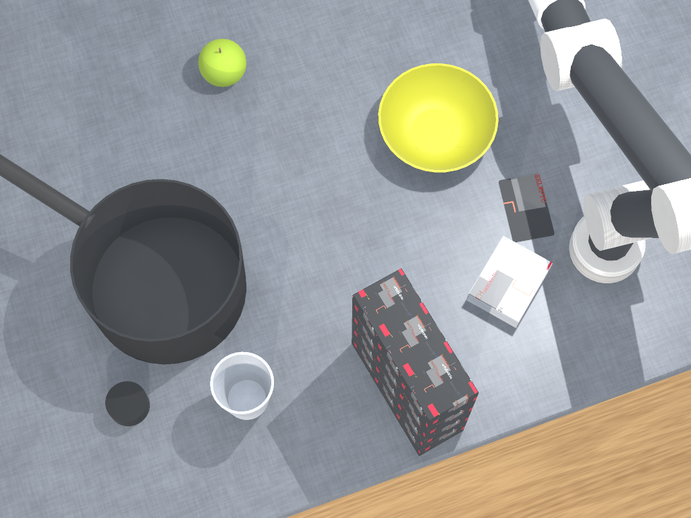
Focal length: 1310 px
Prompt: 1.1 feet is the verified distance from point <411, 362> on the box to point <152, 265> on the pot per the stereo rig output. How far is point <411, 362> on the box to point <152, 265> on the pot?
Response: 1.1 feet

